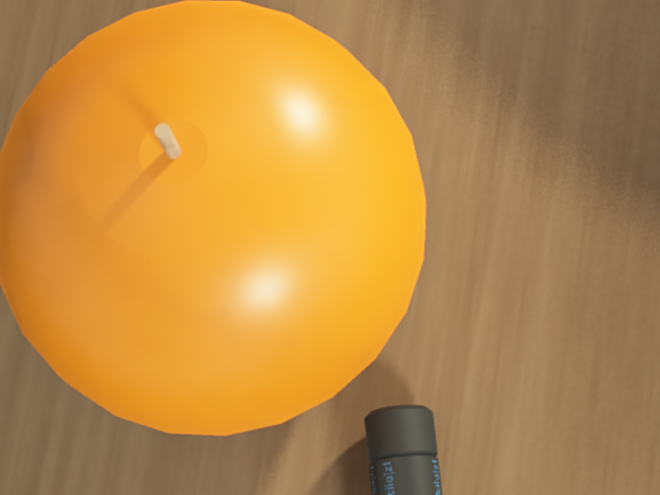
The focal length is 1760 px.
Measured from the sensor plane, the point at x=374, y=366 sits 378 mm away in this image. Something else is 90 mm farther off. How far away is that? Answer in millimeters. 468
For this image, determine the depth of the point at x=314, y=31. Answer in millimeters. 339
